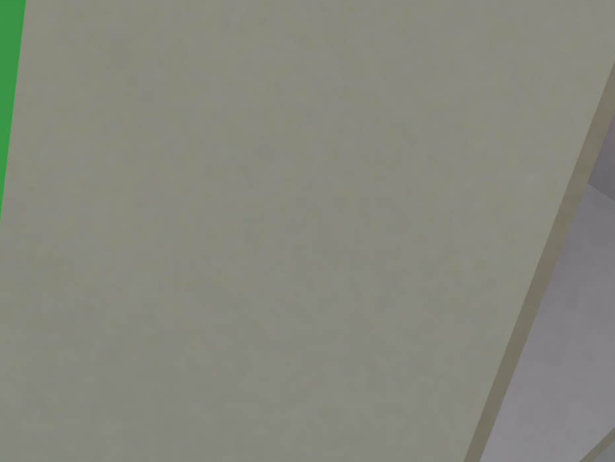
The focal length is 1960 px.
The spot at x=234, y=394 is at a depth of 57 cm.
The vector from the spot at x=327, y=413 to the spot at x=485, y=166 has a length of 11 cm.
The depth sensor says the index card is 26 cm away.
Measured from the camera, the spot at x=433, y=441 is 52 cm away.
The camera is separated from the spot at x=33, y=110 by 57 cm.
